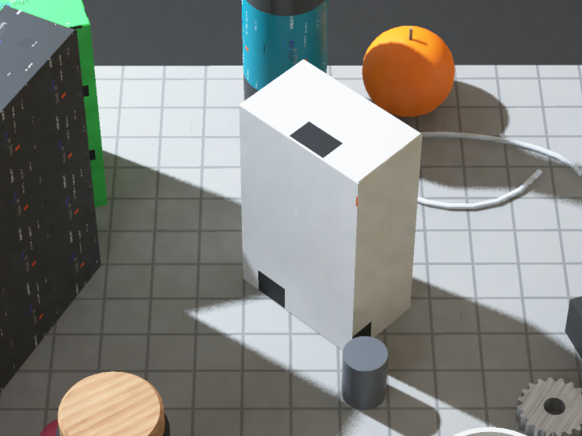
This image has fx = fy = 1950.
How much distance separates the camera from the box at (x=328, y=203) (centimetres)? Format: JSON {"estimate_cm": 118.6}
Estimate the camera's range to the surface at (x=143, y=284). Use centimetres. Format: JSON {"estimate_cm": 131.1}
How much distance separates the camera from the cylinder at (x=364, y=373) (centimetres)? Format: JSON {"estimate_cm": 121}
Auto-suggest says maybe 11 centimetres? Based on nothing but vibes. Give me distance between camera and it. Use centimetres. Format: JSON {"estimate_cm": 121}
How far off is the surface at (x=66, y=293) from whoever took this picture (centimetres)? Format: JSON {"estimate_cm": 128.6}
